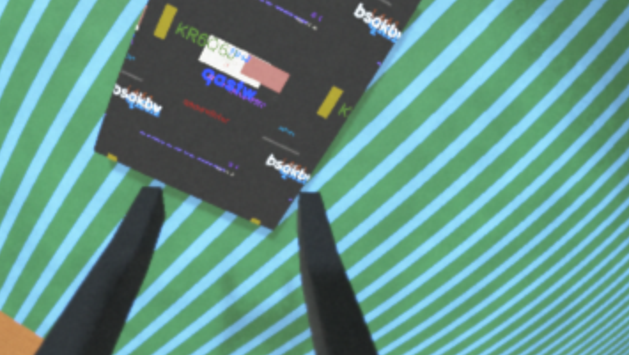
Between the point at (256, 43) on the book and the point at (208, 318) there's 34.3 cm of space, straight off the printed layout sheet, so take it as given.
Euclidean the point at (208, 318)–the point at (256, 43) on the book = 34.3 cm
